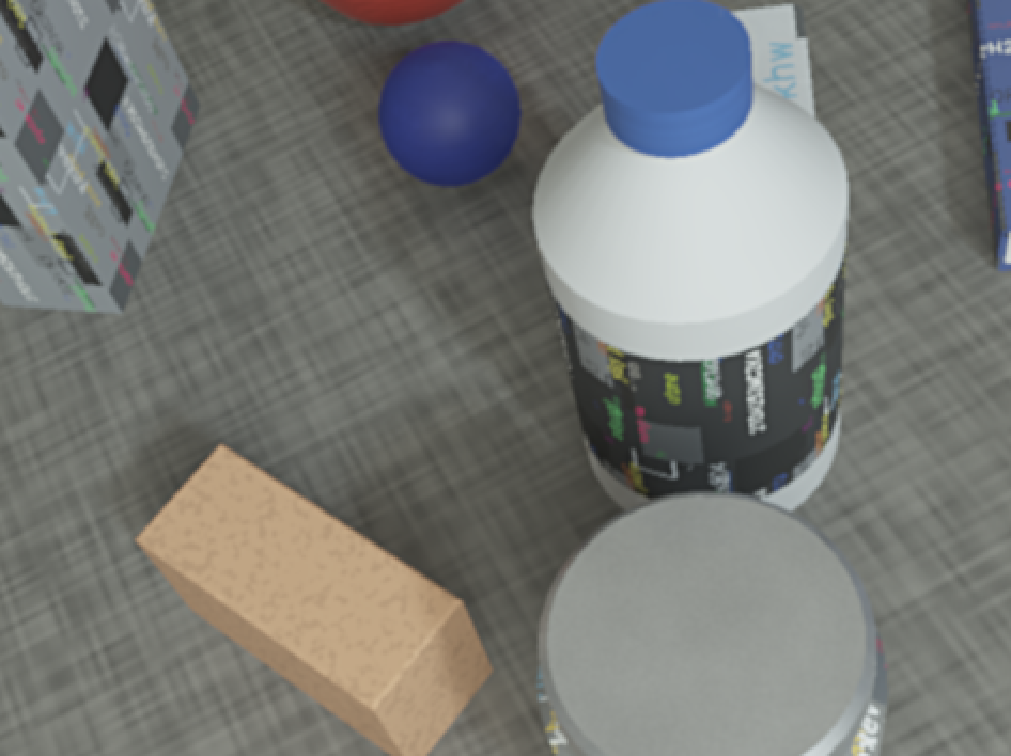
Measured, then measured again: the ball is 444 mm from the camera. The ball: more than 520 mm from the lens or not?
No.
